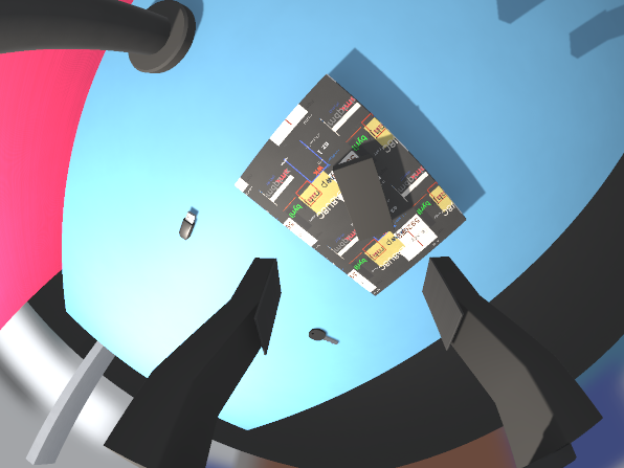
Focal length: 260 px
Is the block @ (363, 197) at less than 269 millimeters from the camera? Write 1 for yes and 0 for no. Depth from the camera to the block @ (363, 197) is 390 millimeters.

0

